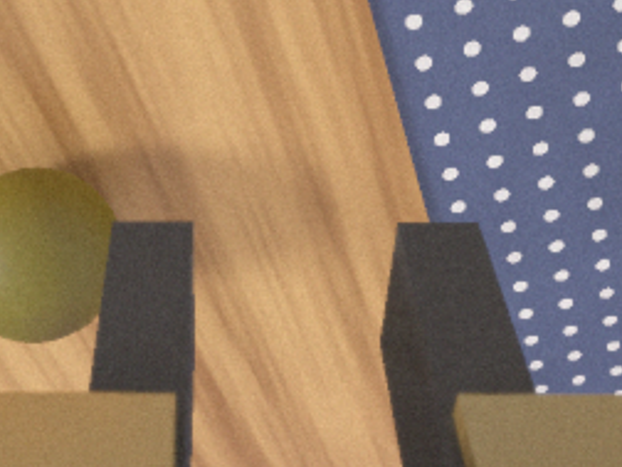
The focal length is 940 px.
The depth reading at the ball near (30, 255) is 207 mm.
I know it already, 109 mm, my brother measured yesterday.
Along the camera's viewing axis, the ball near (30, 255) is 109 mm out.
